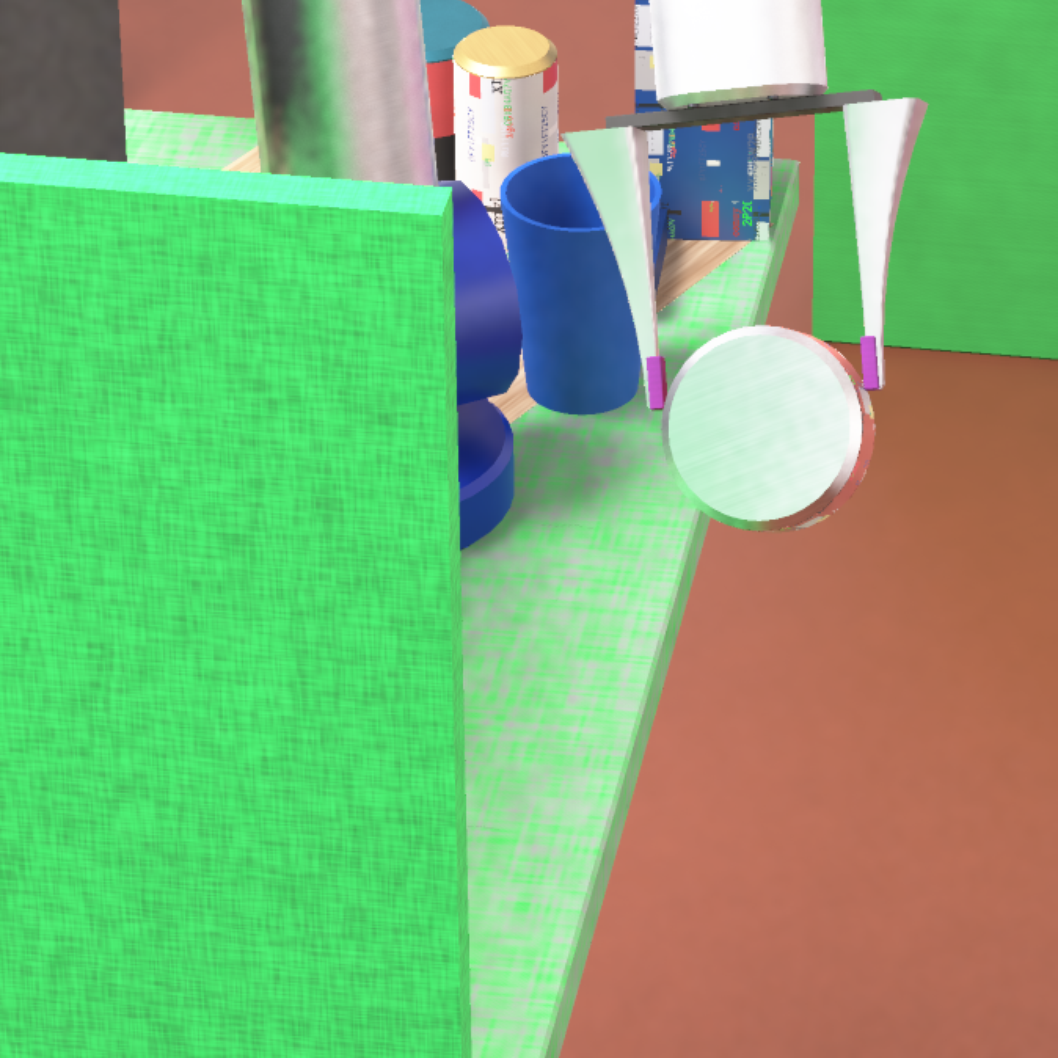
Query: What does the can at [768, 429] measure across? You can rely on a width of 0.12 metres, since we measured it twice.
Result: 0.12 metres
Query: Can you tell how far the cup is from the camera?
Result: 4.05 metres
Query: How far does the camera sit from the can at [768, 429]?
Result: 3.38 metres
